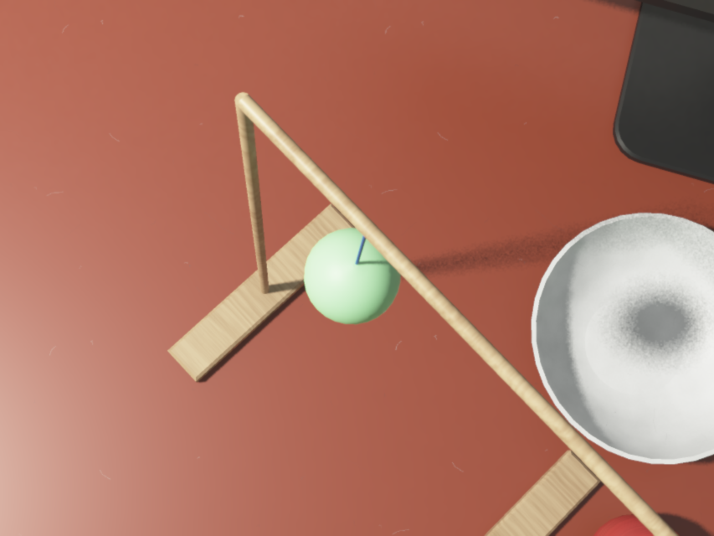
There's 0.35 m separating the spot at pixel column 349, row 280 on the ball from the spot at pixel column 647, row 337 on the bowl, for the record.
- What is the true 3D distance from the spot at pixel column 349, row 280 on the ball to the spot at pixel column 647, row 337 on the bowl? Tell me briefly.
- Straight line: 0.35 m.
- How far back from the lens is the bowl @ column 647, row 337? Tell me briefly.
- It's 0.675 m away.
